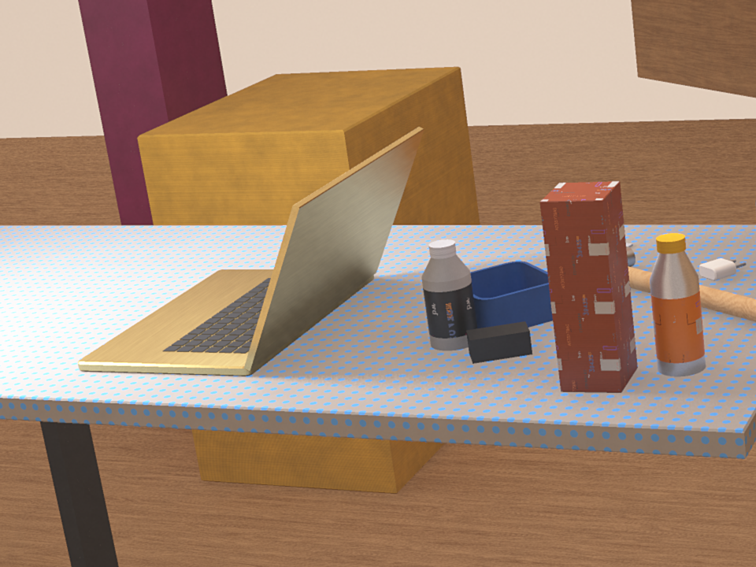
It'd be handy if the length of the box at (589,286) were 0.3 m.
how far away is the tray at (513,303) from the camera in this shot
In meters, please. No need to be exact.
1.9
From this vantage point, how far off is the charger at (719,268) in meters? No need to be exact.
2
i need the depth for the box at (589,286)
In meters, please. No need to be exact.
1.7
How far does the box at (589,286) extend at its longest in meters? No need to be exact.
0.2
